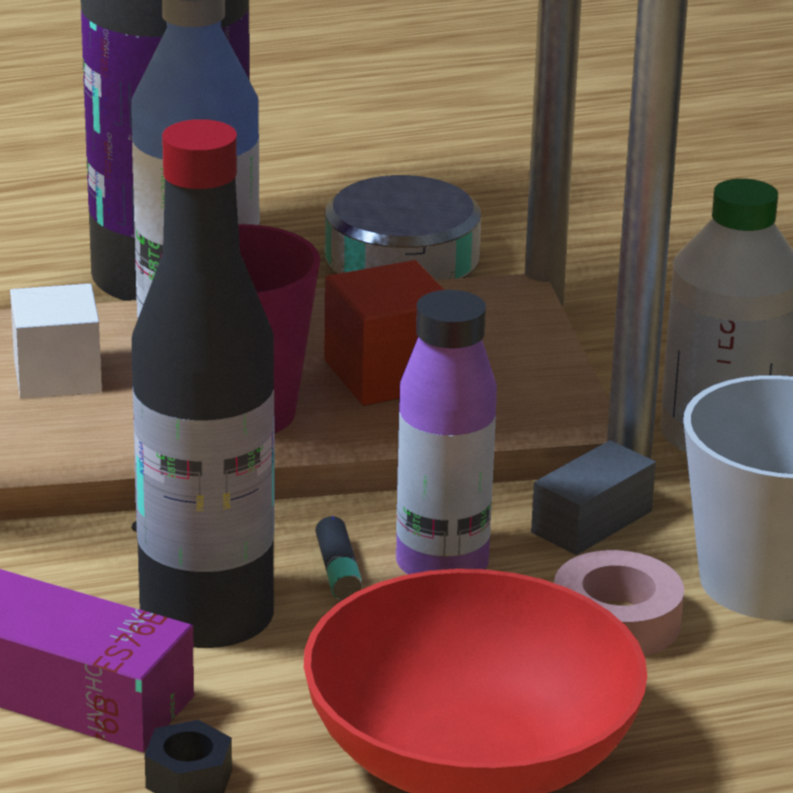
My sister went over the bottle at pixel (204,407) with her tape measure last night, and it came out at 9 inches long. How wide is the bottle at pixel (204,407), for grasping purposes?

approximately 2 inches

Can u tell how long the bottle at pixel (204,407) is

9 inches

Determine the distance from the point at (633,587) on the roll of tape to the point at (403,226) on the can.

approximately 12 inches

